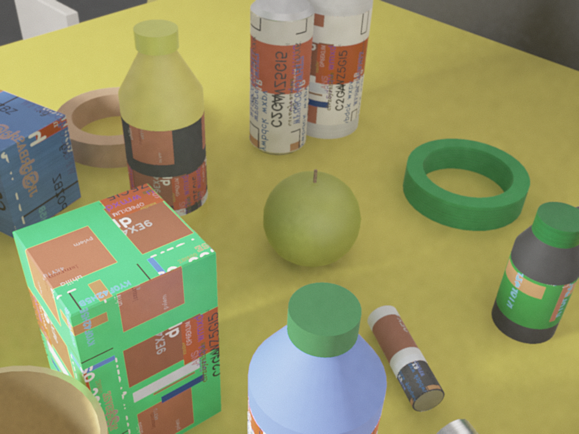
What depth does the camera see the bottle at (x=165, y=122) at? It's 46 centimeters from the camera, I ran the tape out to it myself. No need to estimate: it's 46 centimeters.
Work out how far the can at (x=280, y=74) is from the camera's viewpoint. Depth: 55.9 centimeters.
